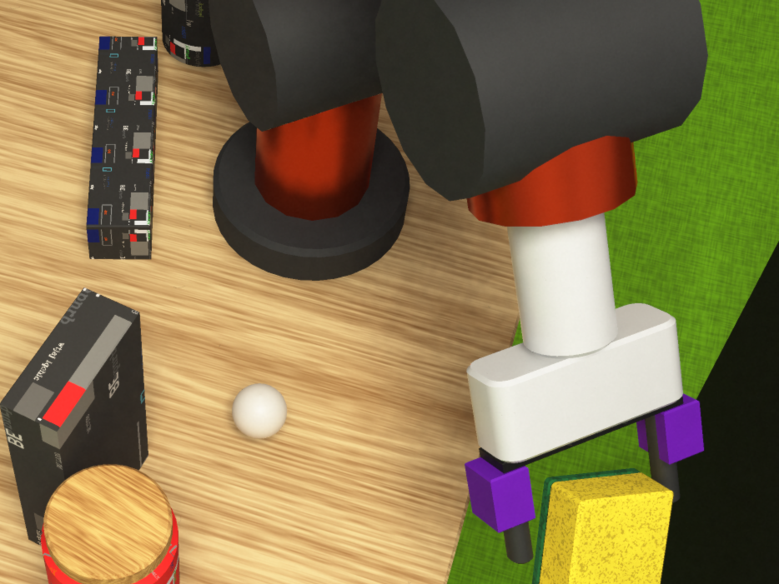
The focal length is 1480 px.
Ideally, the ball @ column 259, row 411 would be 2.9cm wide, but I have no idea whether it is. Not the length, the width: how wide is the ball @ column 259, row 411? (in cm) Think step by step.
Distance ≈ 94.5 cm
Edge pixels: (232, 411), (286, 411)
Size in the image = 286 − 232 = 54 px
Physical size = distance × size in the image / focal length = 94.5 × 54 / 1480 = 3.4 cm
